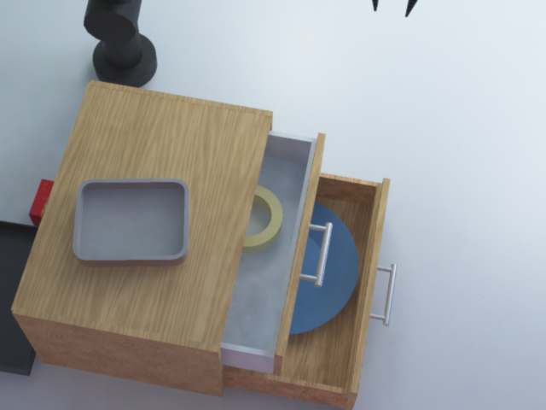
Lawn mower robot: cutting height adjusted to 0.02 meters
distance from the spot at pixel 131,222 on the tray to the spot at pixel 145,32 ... 0.56 meters.
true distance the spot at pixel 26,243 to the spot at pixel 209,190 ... 0.38 meters.
